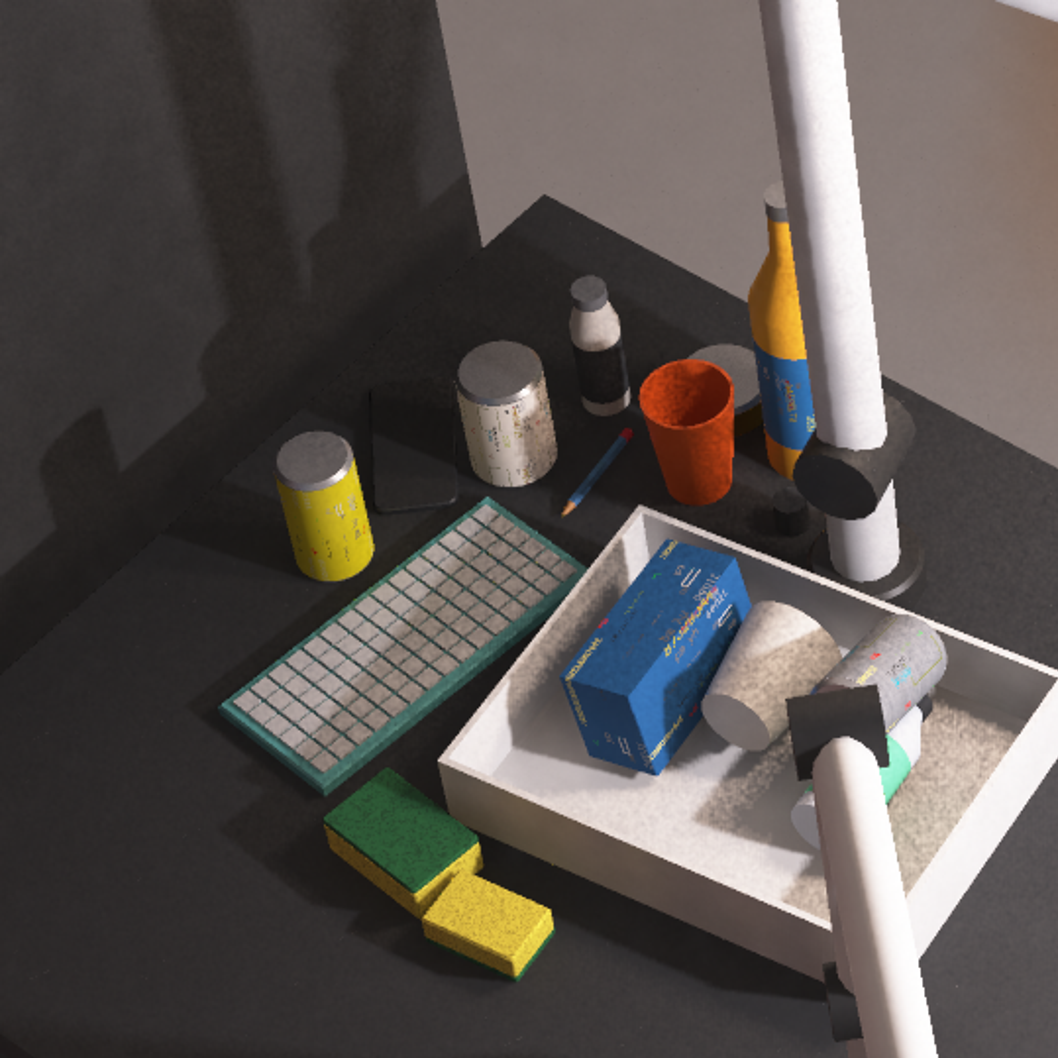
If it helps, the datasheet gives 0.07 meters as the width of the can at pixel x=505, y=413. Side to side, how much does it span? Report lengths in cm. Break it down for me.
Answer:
Actual size = 7.0 cm (your figure)
So the width is 7.0 cm.
